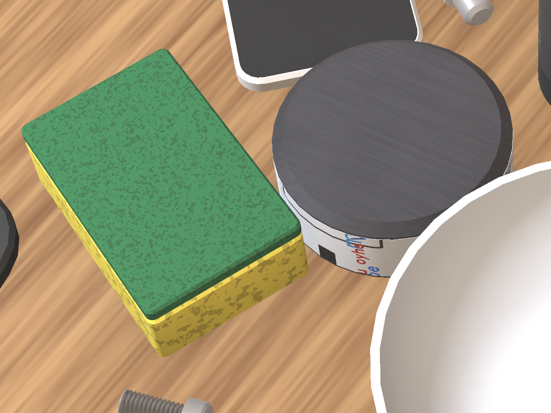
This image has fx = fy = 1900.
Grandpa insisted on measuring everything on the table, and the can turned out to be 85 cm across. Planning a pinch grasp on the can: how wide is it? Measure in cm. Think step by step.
85 cm can't be right, so I'll go by the picture.
Distance from the camera: about 67.2 cm
Edges: (298, 218), (476, 65)
Apparent size = sqrt((476 - 298)^2 + (218 - 65)^2) = 235 px
Actual size = distance from the camera * apparent size / focal length = 67.2 * 235 / 1900 = 8.3 cm
